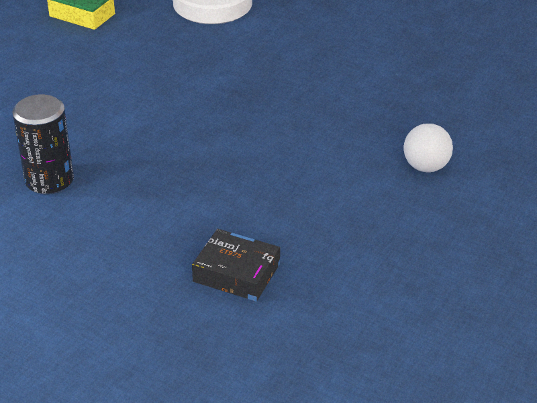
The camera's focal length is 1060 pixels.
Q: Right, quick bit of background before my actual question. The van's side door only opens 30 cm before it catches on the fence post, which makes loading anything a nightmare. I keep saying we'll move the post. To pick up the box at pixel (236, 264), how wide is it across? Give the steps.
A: Distance ≈ 128.8 cm
Endpoints: (200, 252), (272, 275)
Size in the image = √((272 − 200)² + (275 − 252)²) = 76 px
Actual size = distance × size in the image ÷ focal length = 128.8 × 76 ÷ 1060 = 9.2 cm
